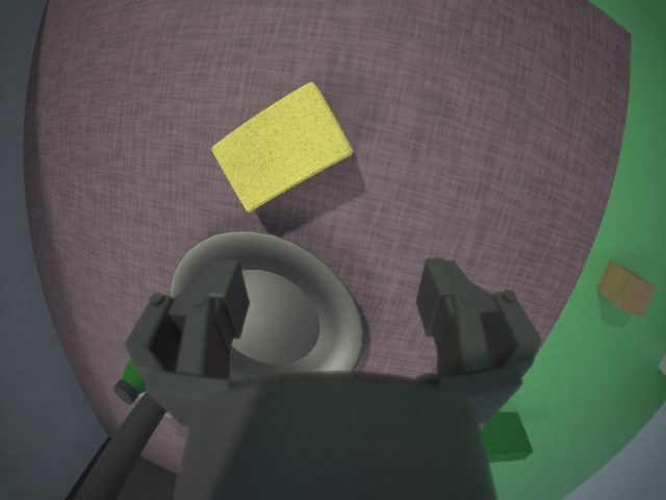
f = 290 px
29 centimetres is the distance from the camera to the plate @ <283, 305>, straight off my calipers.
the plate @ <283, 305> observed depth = 29 centimetres
